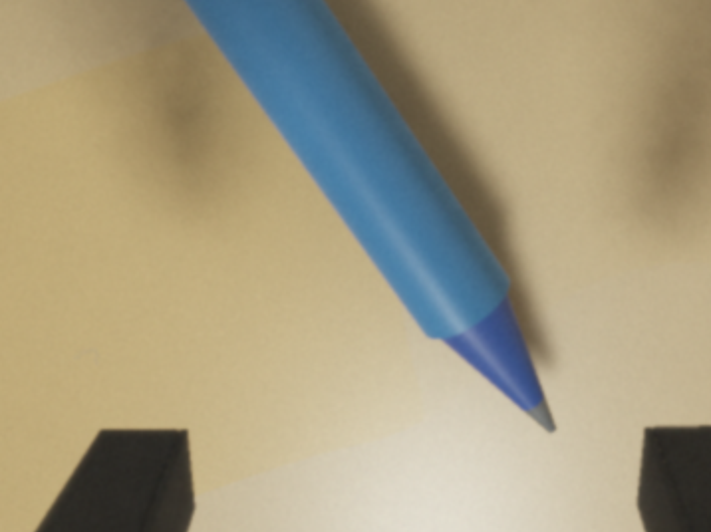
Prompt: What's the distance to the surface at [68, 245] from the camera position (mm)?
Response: 152 millimeters

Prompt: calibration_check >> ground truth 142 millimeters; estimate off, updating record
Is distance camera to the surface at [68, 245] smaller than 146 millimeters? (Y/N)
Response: Y

